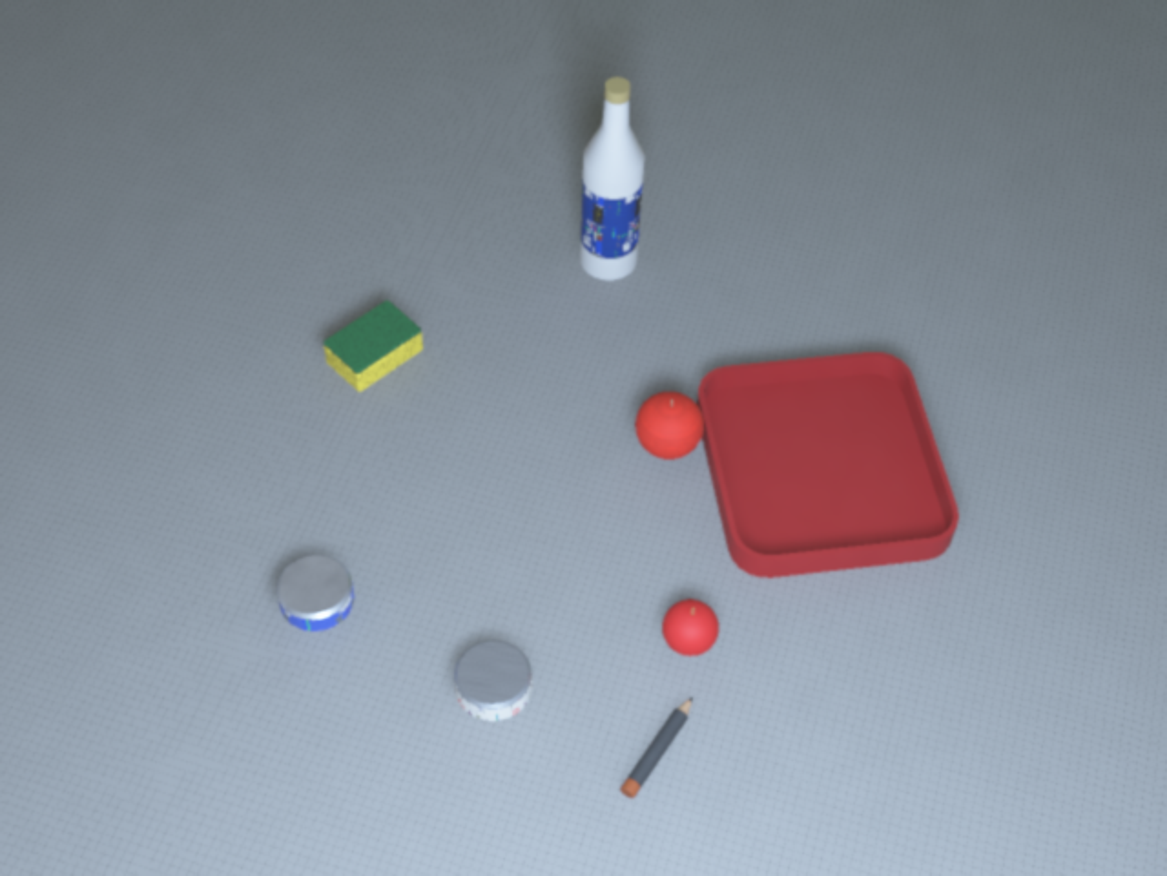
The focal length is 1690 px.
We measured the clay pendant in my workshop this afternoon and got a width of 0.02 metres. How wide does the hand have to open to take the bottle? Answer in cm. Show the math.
Depth: about 210.3 cm
Edges: (584, 176), (642, 180)
Size in pixels = sqrt((642 - 584)^2 + (180 - 176)^2) = 58 px
True size = depth * size in pixels / focal length = 210.3 * 58 / 1690 = 7.2 cm
